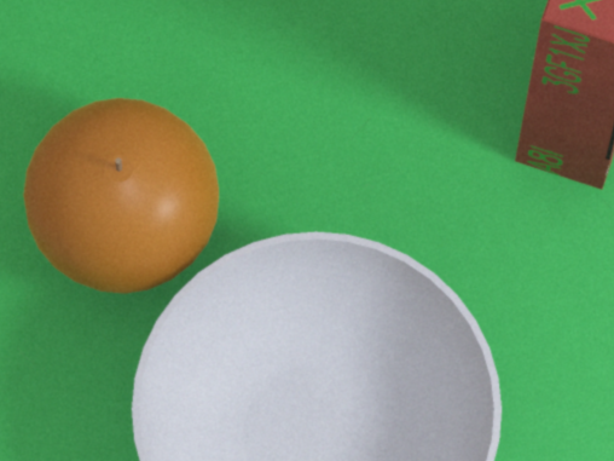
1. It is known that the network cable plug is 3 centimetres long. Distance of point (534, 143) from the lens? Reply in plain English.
Approximately 186 centimetres.
